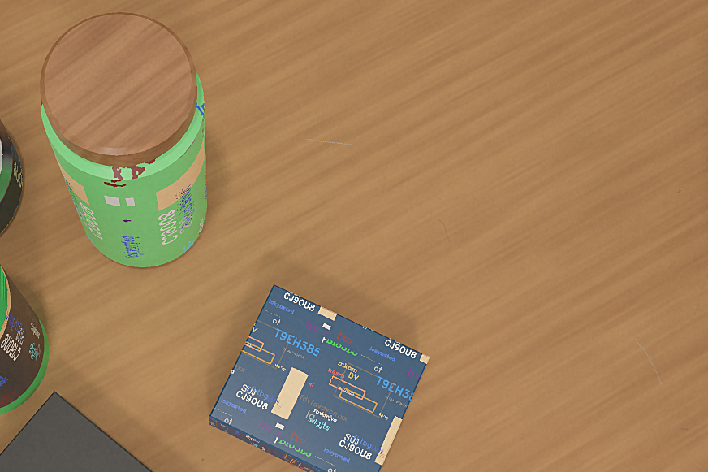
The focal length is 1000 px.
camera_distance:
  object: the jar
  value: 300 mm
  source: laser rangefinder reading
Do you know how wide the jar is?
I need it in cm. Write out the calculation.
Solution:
Distance from the camera ≈ 30.0 cm (given)
Edges: (50, 144), (204, 135)
Apparent span = √((204 − 50)² + (144 − 135)²) = 154 px
Actual span = distance from the camera × apparent span ÷ focal length = 30.0 × 154 ÷ 1000 = 4.6 cm
